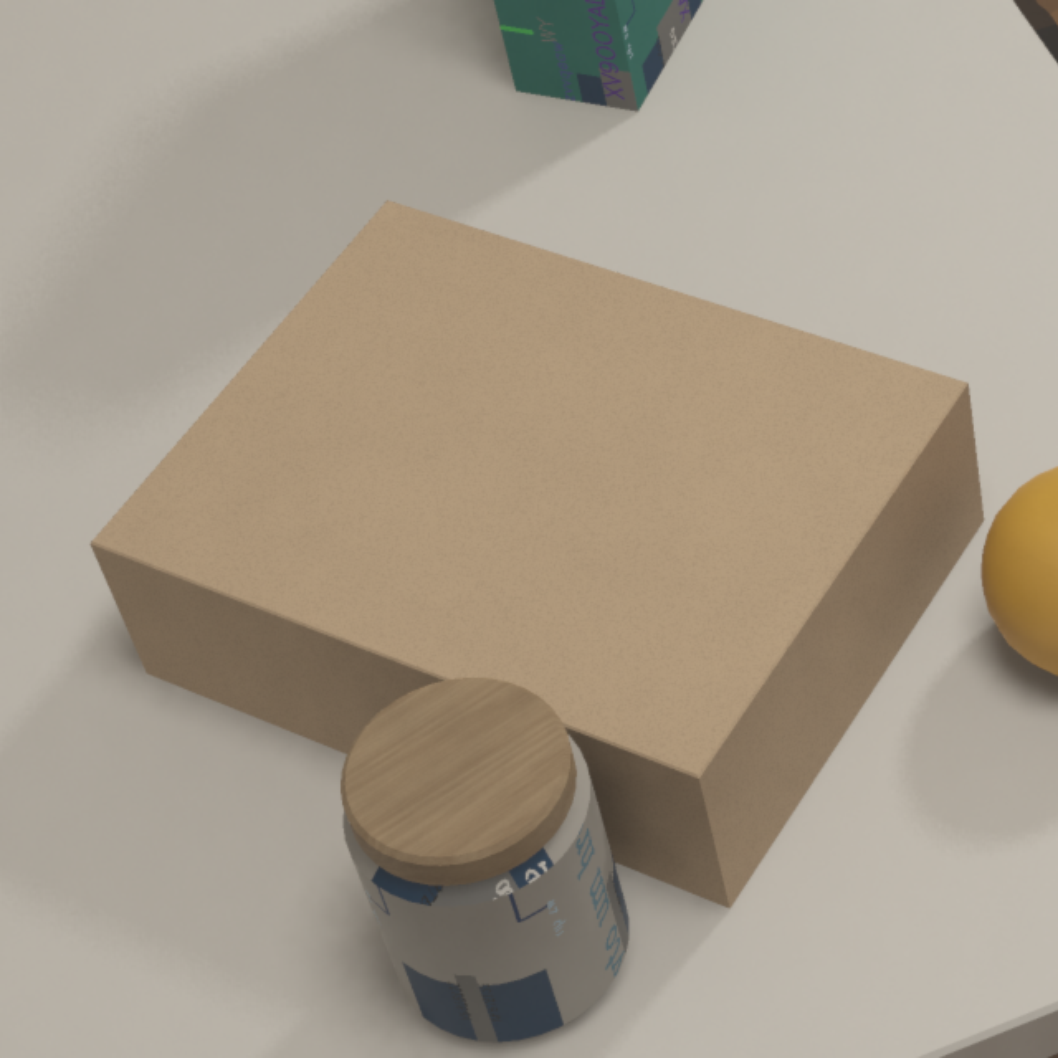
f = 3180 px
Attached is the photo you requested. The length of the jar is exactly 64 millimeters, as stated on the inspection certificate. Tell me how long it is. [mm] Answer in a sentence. The span of the jar along its longest direction is 64 millimeters.
